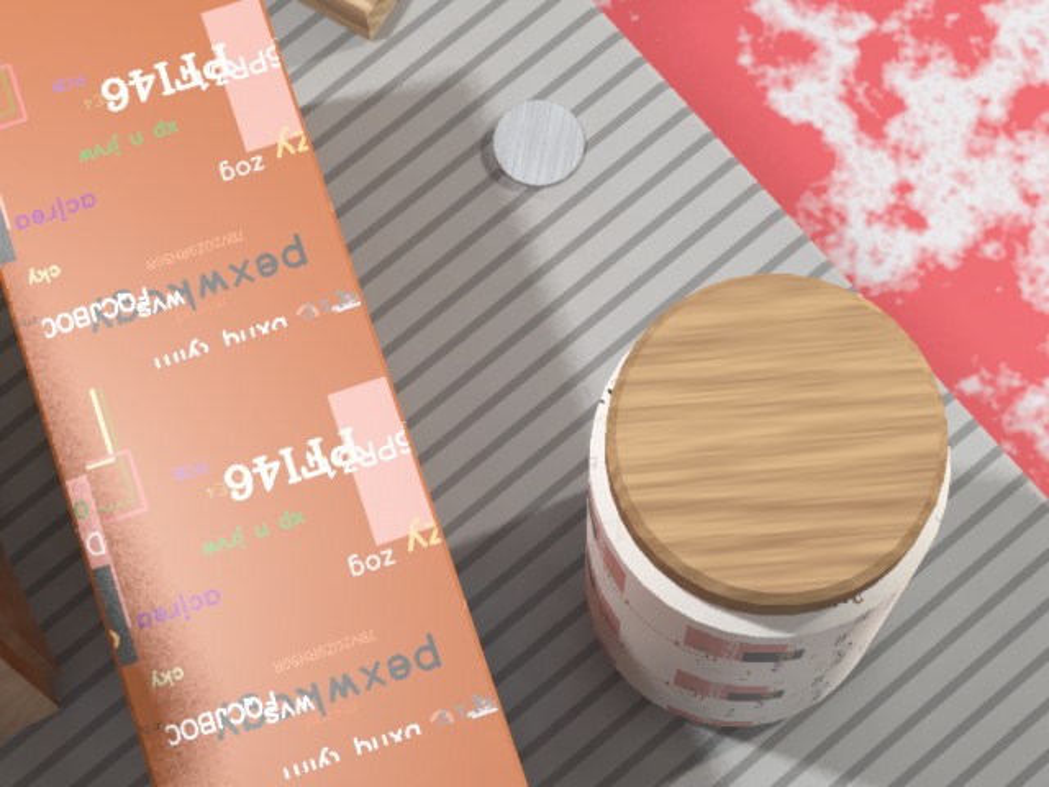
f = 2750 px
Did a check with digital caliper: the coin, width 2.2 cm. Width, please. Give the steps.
True size = 2.2 cm (as stated)
So the width is 2.2 cm.
